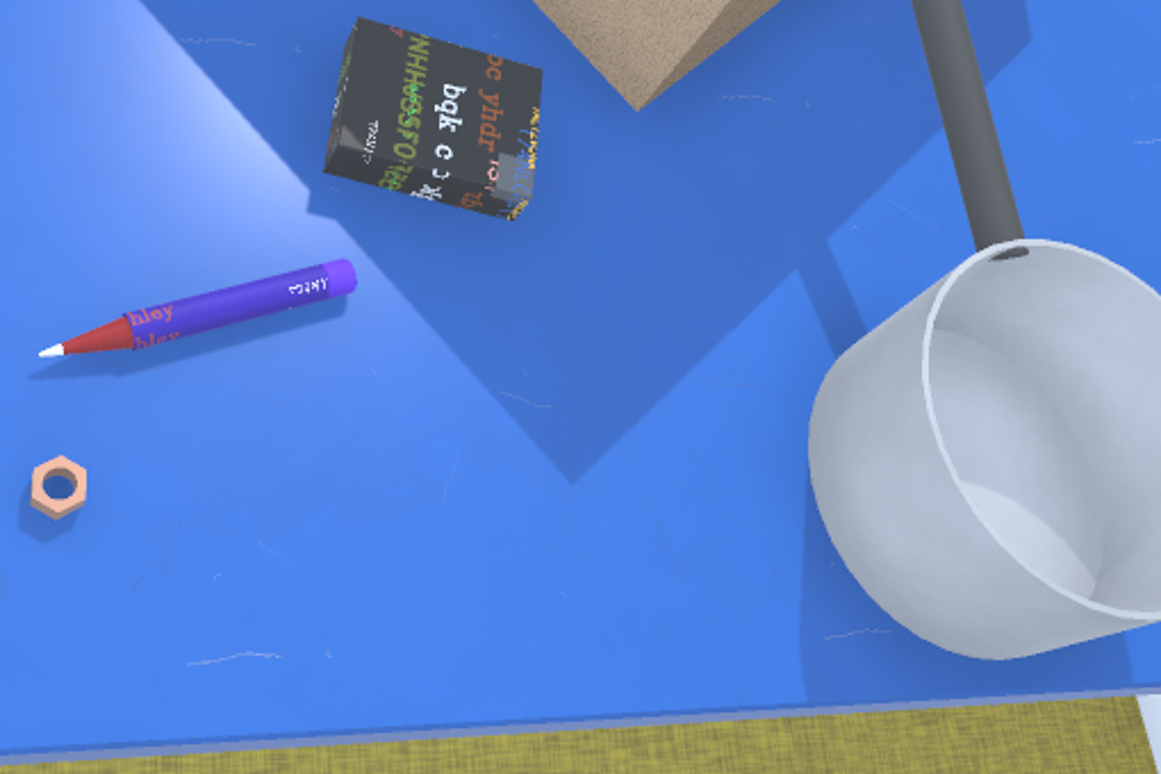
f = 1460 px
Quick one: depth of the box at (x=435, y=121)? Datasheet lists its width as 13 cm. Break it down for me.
Real size = 13.0 cm, as given
Opposite edges: (337, 93), (535, 144)
Size in the image = √((535 - 337)² + (144 - 93)²) = 204 px
Distance = focal length × real size / size in the image = 1460 × 13.0 / 204 = 93.0 cm
